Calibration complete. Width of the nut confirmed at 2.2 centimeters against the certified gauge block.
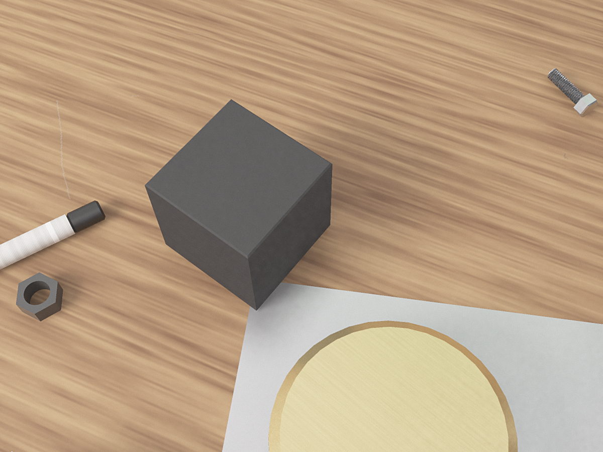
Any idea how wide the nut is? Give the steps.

Physical size ≈ 2.2 cm (given)
Answer: 2.2 cm
